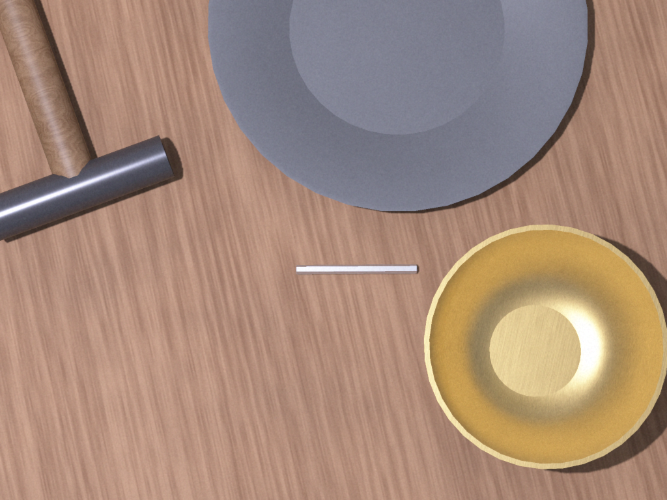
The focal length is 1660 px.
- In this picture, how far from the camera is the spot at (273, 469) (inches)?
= 38.6
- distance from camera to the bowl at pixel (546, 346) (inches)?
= 38.8
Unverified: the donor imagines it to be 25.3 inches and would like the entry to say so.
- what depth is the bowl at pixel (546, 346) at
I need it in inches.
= 38.8
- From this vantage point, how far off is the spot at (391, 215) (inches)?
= 39.3
